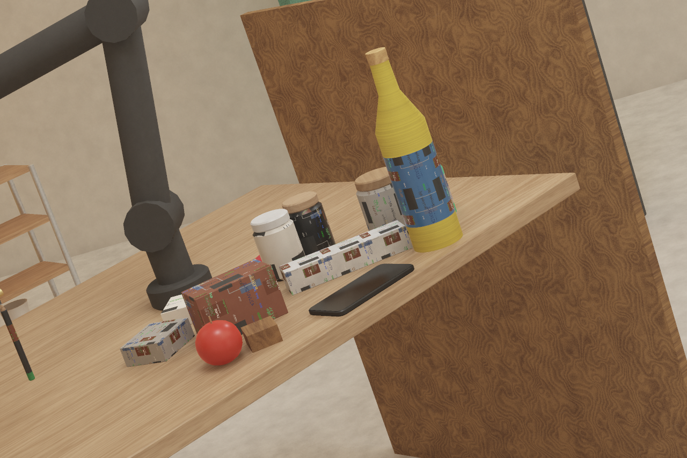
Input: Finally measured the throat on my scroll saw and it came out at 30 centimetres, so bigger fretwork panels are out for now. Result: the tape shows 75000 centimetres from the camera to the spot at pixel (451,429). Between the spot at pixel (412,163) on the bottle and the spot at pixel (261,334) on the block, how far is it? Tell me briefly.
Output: roughly 34 centimetres
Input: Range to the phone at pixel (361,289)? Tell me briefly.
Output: About 221 centimetres.
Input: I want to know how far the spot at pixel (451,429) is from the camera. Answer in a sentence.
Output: About 311 centimetres, going by the photo. Is 75000 centimetres a typo?
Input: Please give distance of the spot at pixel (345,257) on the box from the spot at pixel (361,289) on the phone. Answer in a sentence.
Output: It's about 12 centimetres.
